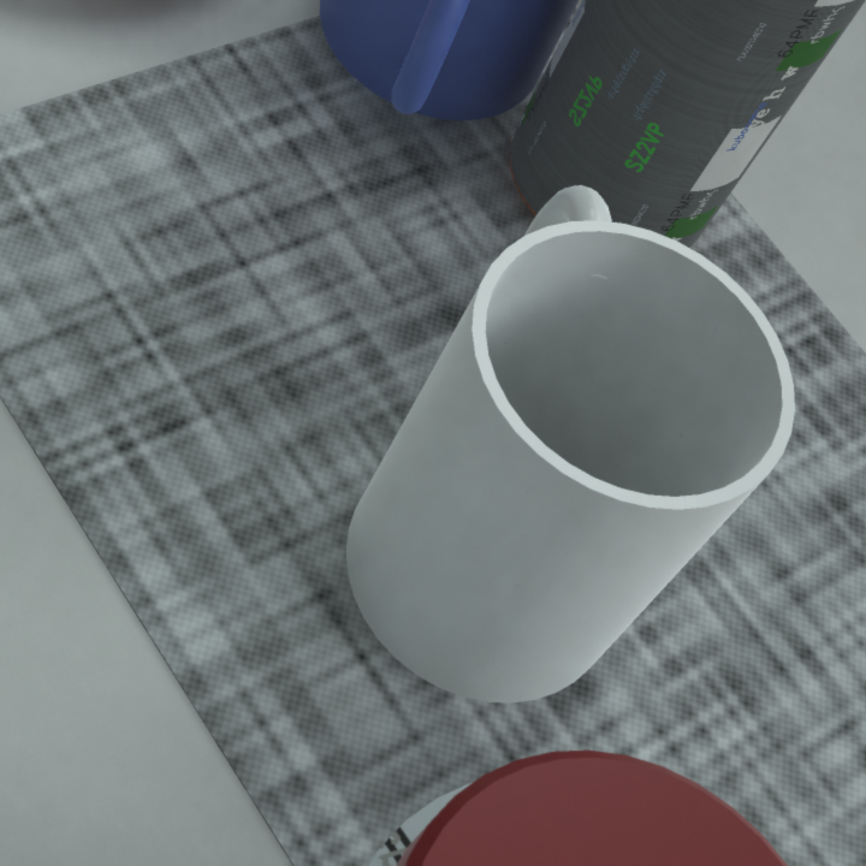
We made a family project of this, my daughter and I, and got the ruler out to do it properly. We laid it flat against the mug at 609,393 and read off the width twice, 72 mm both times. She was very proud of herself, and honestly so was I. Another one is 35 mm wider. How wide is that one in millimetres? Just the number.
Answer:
107
